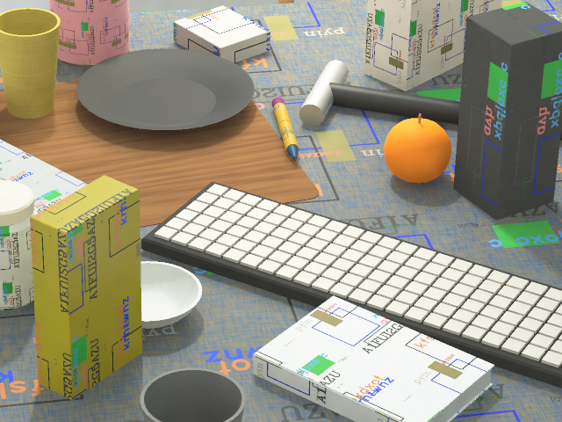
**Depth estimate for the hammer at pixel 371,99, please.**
2.11 m

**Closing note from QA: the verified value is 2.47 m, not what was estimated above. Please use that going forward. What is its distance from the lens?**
2.47 m

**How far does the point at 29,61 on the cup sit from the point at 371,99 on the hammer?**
0.43 m

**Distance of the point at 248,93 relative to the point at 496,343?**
0.6 m

